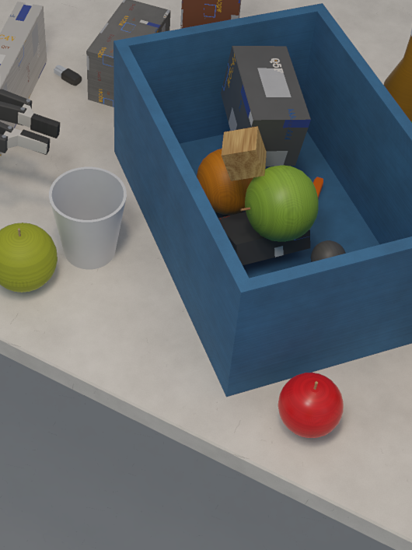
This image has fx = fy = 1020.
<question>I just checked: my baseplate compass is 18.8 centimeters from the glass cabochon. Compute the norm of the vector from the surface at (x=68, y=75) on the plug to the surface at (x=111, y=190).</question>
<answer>That's roughly 28.2 centimeters.</answer>
